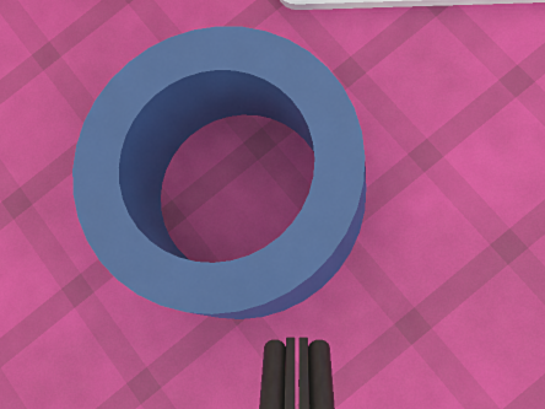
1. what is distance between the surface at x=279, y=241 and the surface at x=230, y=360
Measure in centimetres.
approx. 7.1 centimeters
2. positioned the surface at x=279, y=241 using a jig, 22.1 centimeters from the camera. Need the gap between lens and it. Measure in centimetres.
22.1 centimeters
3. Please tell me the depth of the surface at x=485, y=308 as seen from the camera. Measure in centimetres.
approx. 24.9 centimeters
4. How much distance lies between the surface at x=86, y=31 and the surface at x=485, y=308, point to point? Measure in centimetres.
approx. 23.1 centimeters
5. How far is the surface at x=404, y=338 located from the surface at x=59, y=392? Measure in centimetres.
approx. 15.3 centimeters
